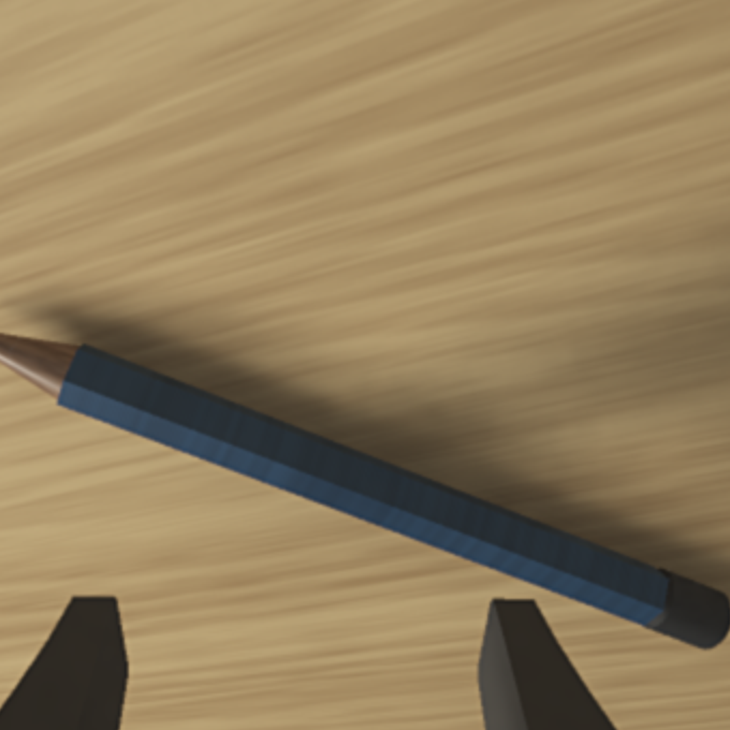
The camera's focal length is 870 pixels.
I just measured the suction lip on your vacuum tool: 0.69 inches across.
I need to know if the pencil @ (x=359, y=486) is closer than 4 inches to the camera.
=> no
